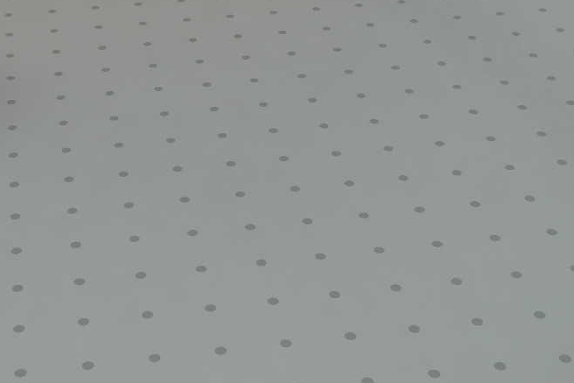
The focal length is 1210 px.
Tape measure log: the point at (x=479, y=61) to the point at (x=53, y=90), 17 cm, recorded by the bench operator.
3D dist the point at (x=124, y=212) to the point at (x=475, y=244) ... 11 cm
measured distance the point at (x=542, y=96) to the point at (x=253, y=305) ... 17 cm
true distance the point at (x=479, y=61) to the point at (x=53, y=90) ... 17 cm
